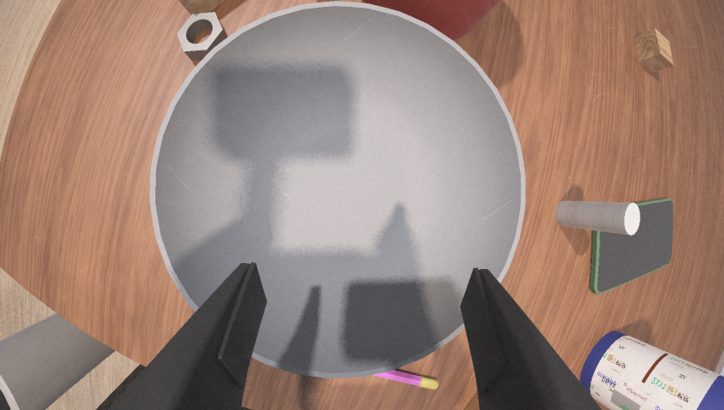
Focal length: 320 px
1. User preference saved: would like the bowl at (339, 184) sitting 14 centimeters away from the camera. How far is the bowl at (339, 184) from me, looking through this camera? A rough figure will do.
The distance between the lens and the bowl at (339, 184) is 17 centimeters.
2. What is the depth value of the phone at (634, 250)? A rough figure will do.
Seen from the camera, the phone at (634, 250) lies at a depth of 20 centimeters.
